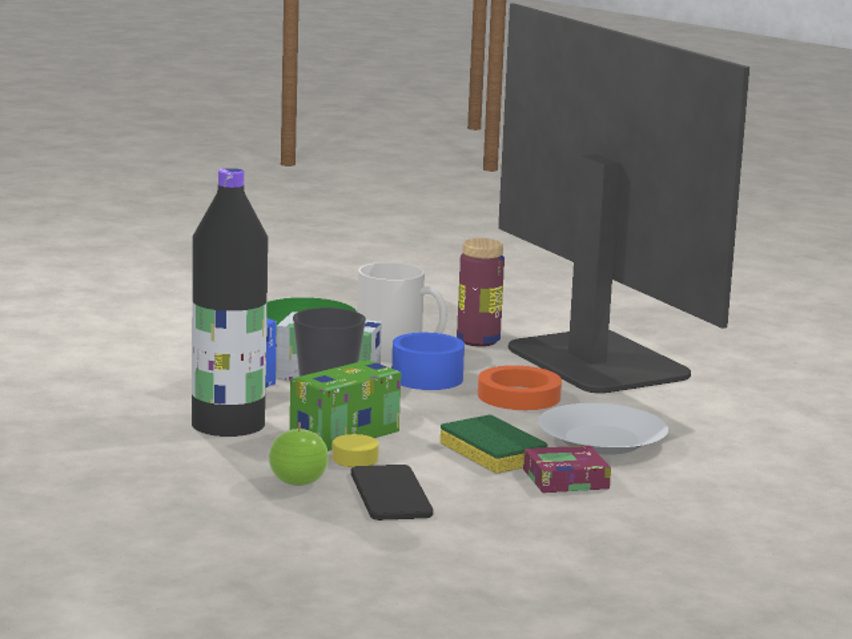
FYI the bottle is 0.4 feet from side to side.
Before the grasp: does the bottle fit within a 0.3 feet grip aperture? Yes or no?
No
